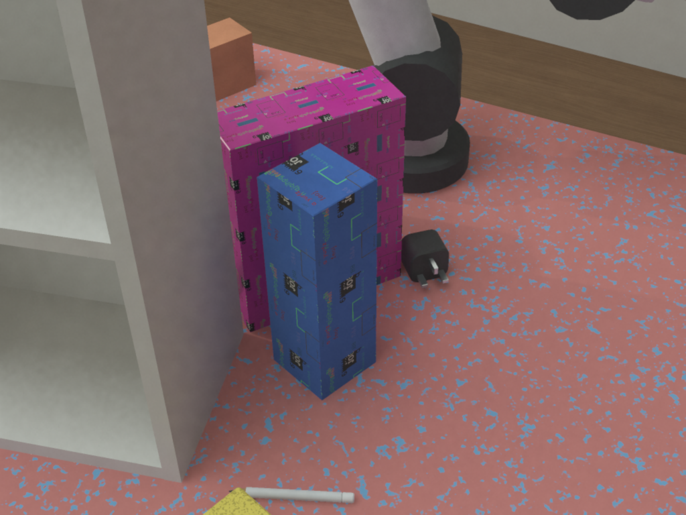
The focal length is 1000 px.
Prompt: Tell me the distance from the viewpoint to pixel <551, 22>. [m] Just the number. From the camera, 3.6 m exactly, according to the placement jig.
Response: 3.6

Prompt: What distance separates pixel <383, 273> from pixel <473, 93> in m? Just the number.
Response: 2.35

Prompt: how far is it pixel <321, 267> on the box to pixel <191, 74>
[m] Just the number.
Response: 0.212

